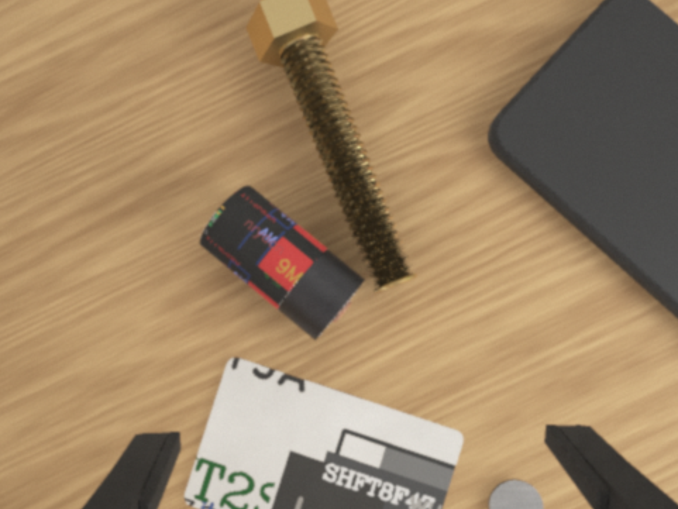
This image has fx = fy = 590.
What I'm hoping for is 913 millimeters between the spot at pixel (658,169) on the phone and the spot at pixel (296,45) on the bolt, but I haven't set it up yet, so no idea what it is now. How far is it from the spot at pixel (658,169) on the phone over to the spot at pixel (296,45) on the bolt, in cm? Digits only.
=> 12.7
